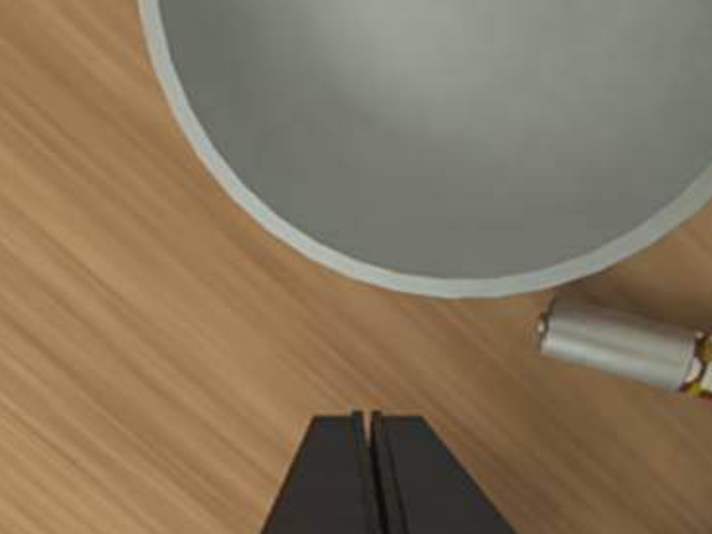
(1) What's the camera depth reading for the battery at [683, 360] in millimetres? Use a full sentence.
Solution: The battery at [683, 360] sits 136 mm from the camera.
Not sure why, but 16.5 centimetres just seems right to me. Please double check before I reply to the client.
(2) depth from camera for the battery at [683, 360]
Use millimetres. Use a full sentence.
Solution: The range from the camera to the battery at [683, 360] is 136 mm.
